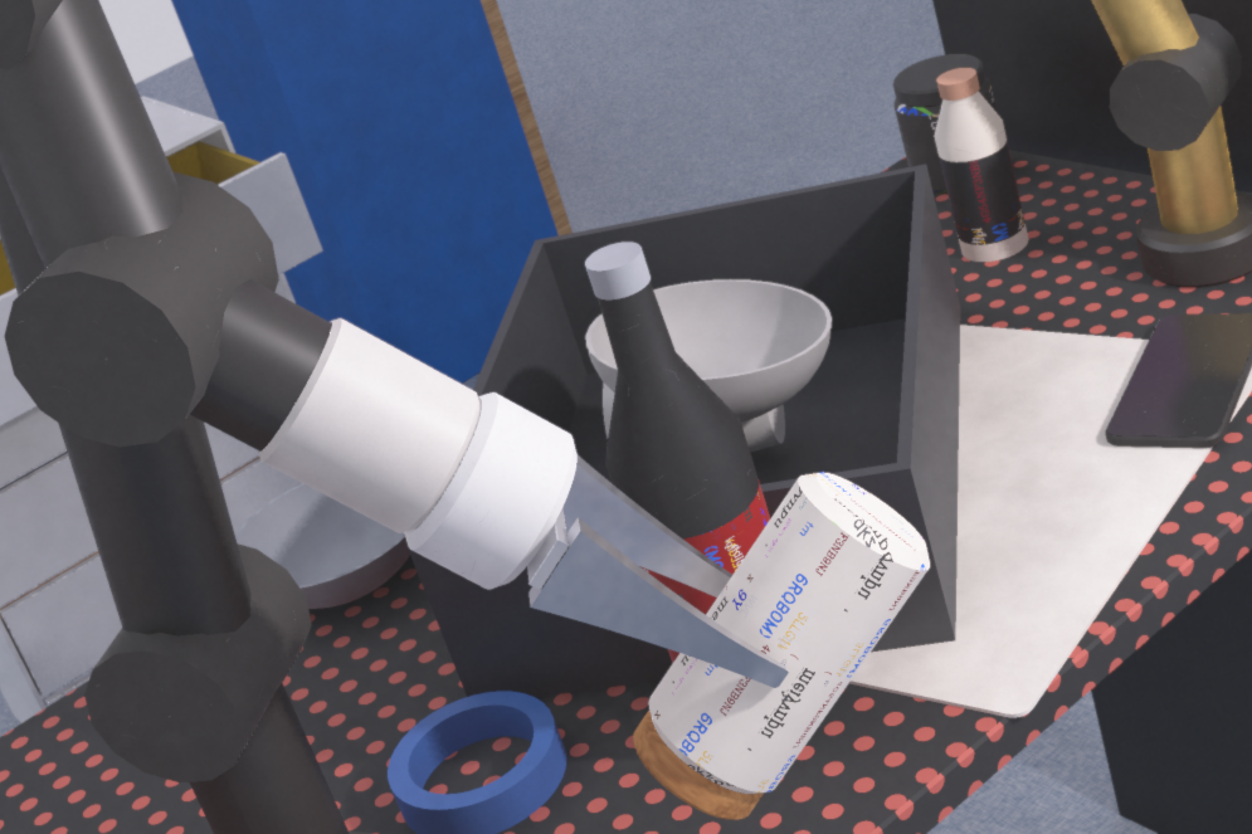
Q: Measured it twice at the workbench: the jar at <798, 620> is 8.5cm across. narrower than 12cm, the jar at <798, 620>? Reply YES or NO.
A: YES
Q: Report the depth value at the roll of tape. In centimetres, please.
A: 141.8
